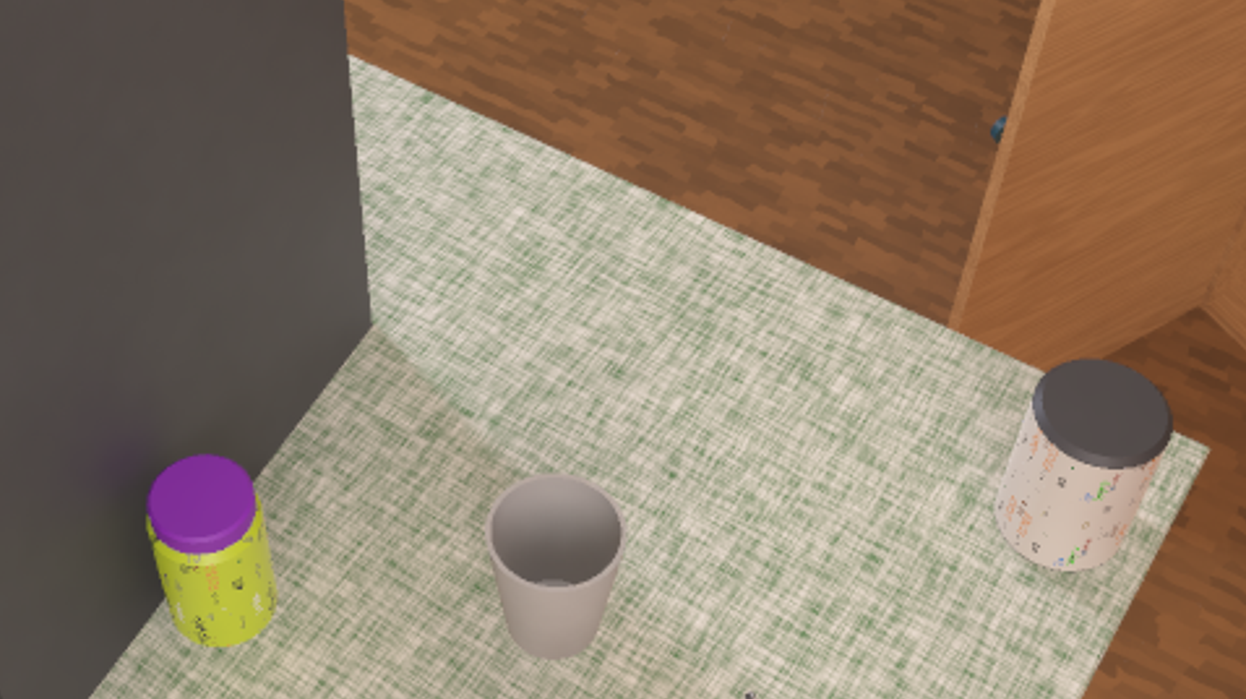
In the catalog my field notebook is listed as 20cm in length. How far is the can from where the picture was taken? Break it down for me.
Actual size ~ 12.5 cm
Opposite edges: (1034, 562), (1125, 366)
Size in the image = sqrt((1125 - 1034)**2 + (562 - 366)**2) = 216 px
Focal length ~ 1850 px
Distance = focal length * actual size / size in the image = 1850 * 12.5 / 216 = 107.1 cm
